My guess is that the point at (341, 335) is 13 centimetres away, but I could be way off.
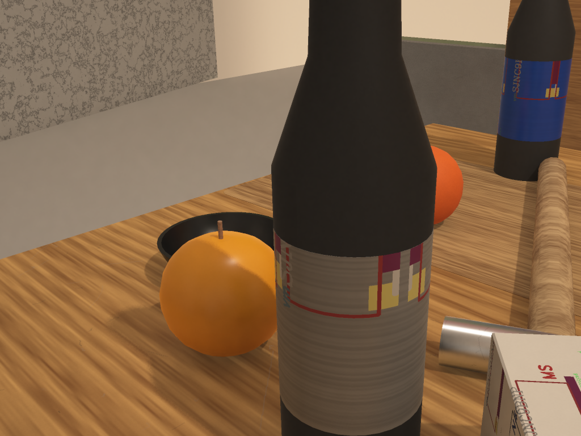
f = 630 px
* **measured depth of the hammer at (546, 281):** 38 centimetres
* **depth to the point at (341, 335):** 22.5 centimetres
